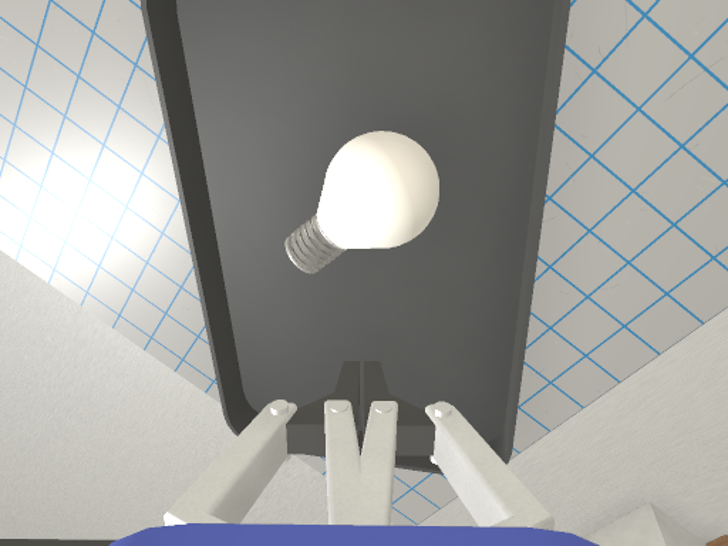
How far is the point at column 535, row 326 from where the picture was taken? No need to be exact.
It's roughly 29 centimetres from the lens.
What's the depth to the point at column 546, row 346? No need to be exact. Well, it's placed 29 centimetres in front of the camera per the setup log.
That's 29 centimetres.
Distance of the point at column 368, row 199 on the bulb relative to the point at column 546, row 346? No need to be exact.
It comes to 15 centimetres.
